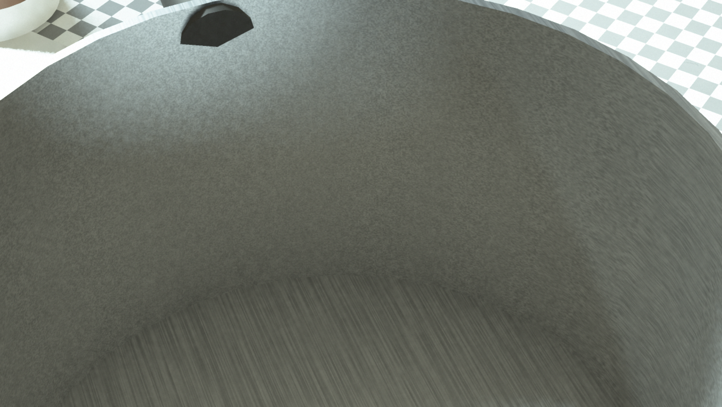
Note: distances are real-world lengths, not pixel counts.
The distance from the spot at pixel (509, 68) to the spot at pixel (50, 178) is 13 cm.
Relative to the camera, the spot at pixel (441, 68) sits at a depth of 39 cm.
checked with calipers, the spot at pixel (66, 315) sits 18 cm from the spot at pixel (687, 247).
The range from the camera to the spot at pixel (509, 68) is 38 cm.
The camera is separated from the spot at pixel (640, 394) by 40 cm.
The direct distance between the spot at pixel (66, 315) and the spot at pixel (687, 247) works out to 18 cm.
